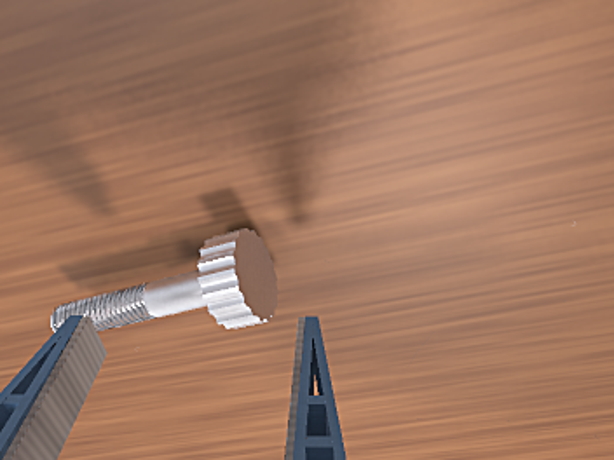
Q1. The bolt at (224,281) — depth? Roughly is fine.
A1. 11 centimeters

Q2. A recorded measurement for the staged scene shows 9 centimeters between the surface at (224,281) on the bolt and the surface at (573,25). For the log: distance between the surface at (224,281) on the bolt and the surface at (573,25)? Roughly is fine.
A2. 9 centimeters

